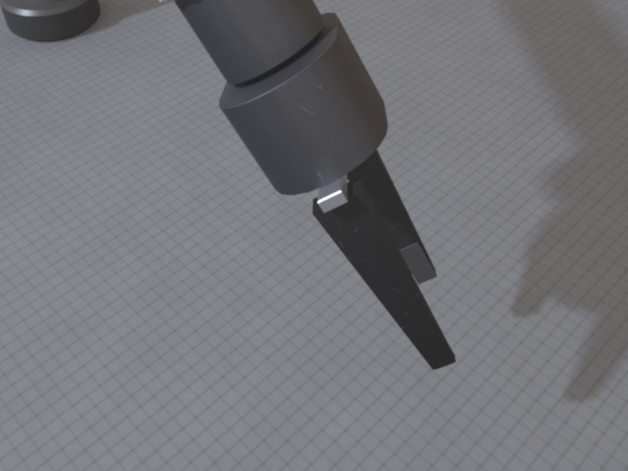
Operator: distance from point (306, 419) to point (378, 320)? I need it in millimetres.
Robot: 86
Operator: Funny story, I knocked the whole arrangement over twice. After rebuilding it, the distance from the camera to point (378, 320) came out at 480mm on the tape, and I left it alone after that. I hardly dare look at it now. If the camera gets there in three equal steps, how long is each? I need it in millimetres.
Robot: 160
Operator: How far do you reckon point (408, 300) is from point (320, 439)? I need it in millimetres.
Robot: 148
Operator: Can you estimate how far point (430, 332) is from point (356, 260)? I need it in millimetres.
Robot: 59
